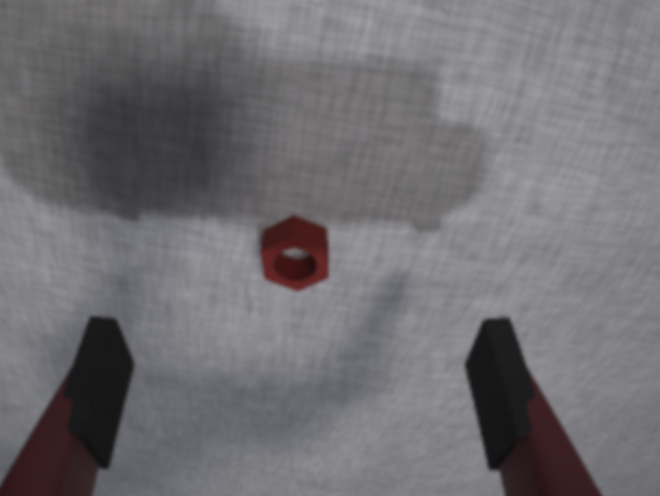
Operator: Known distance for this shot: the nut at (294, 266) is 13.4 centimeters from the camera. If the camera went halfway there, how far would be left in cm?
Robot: 6.7 centimeters.
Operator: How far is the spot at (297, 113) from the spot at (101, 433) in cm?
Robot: 7.7 centimeters.
